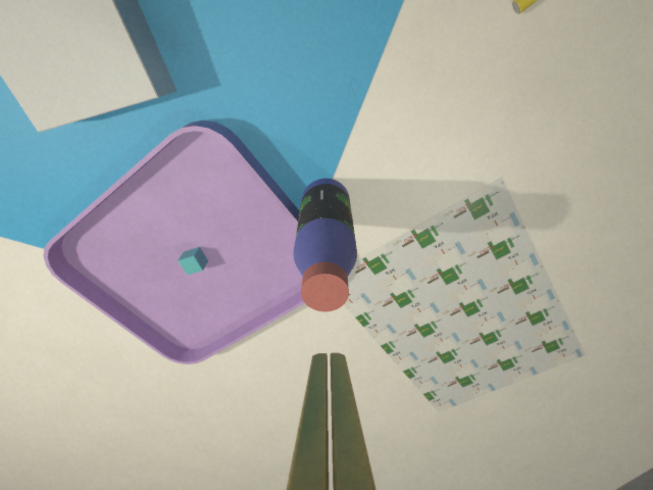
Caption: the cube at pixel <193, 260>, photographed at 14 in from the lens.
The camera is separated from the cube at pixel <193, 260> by 14 in.
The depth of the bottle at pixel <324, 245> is 9 in.
